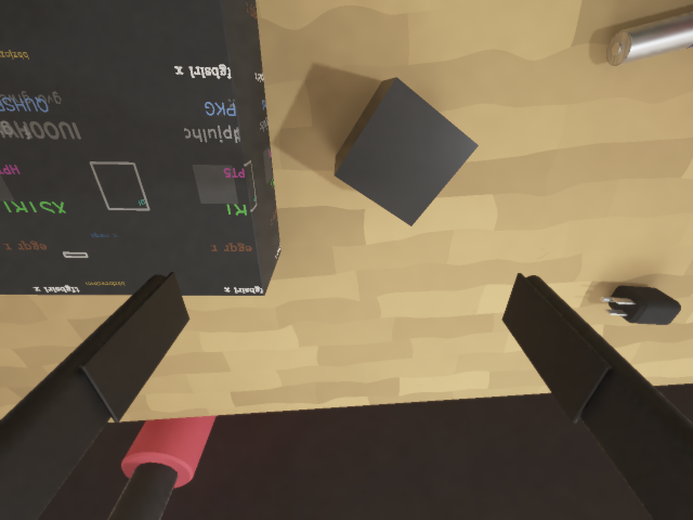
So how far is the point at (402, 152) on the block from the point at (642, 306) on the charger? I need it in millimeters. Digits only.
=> 261
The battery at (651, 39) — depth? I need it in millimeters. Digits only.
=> 169
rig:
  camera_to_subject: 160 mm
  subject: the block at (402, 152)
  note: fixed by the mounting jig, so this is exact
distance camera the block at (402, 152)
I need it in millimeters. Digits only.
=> 160
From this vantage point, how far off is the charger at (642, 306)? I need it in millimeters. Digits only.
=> 252
